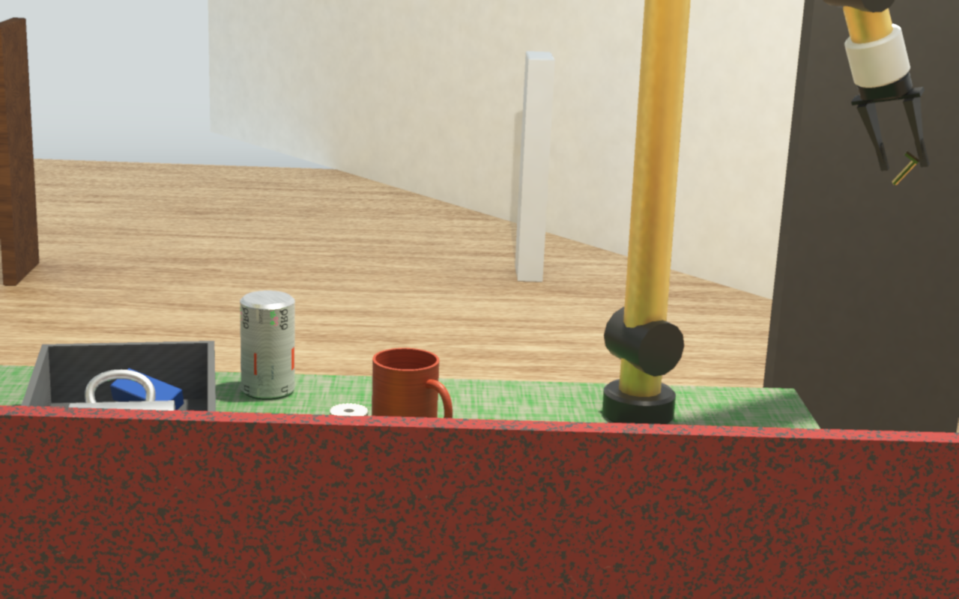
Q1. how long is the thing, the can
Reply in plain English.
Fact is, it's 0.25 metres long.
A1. It's 0.25 metres long.

